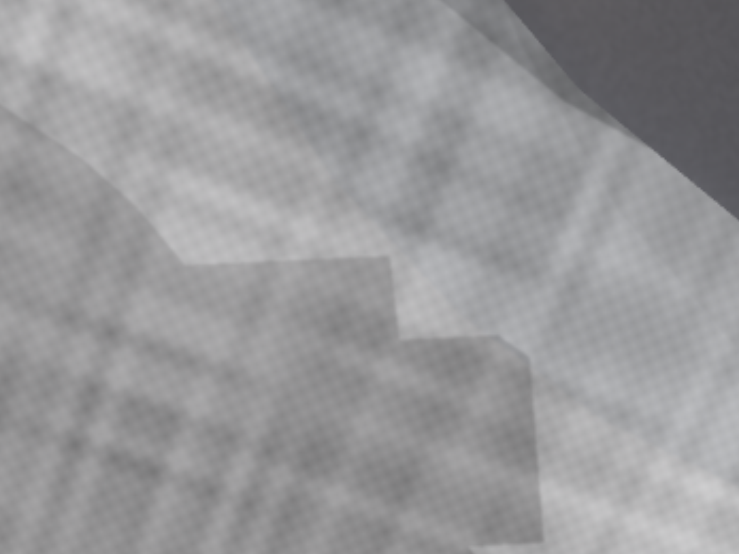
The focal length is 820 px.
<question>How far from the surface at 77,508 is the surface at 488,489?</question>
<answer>4.3 cm</answer>
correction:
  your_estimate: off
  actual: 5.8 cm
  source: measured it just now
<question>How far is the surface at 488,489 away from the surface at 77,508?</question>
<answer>5.8 cm</answer>
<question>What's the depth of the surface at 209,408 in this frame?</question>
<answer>11.3 cm</answer>
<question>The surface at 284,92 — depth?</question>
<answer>10.8 cm</answer>
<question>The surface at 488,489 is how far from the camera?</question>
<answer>11.3 cm</answer>
